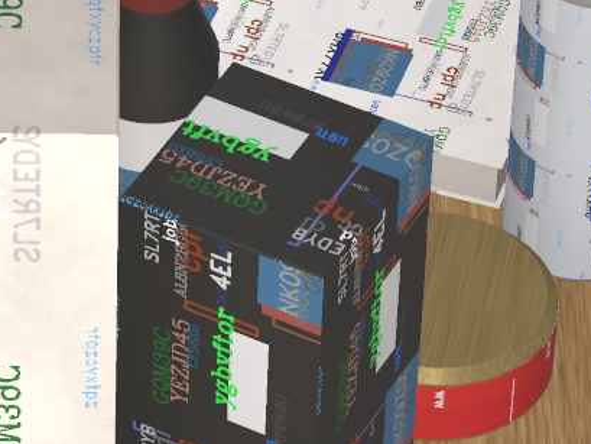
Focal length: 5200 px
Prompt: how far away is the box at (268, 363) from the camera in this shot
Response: 1.6 m

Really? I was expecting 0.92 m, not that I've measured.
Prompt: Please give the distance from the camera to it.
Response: 1.6 m

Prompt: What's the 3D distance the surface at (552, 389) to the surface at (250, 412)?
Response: 0.2 m

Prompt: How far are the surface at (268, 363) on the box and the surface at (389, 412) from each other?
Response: 0.08 m

